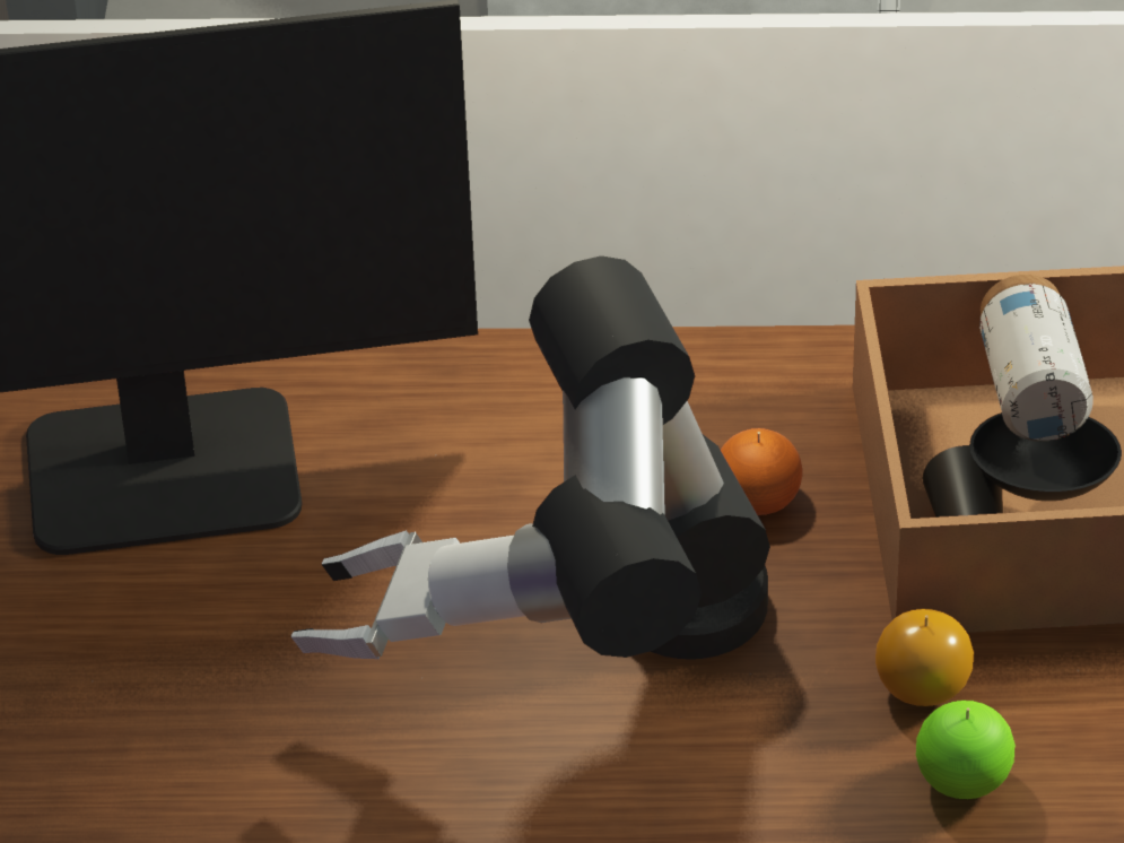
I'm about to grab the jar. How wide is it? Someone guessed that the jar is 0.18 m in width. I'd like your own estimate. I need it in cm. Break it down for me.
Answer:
Distance from the camera ≈ 296.5 cm
Opposite edges: (991, 368), (1078, 346)
Size in pixels = √((1078 − 991)² + (368 − 346)²) = 90 px
Focal length ≈ 3660 px
Physical size = distance from the camera × size in pixels ÷ focal length = 296.5 × 90 ÷ 3660 = 7.3 cm
